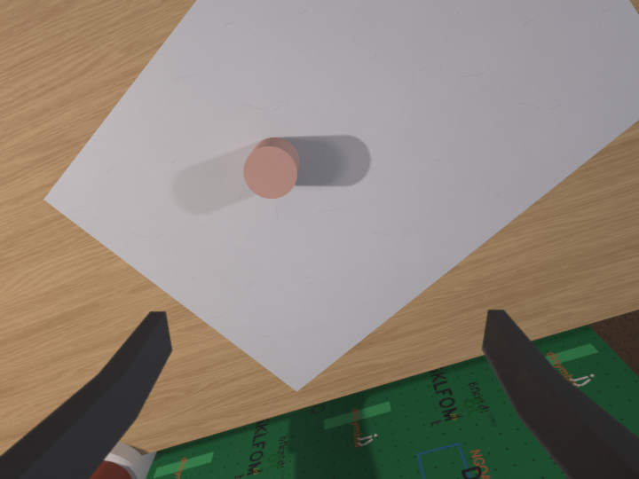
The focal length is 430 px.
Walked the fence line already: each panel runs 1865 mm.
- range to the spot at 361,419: 763 mm
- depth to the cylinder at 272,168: 346 mm
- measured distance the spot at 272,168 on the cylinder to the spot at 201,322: 197 mm
